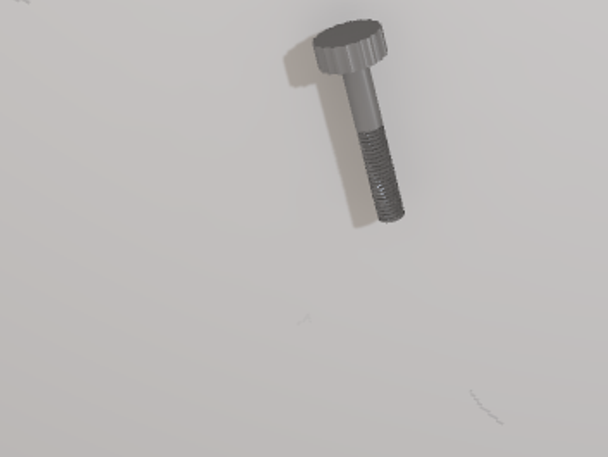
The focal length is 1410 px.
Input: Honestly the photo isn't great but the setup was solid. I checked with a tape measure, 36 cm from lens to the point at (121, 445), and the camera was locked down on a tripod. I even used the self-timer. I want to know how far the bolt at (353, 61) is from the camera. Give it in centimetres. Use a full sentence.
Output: The distance from the camera to the bolt at (353, 61) is 30.2 cm.
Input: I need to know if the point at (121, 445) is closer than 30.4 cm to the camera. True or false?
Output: False.
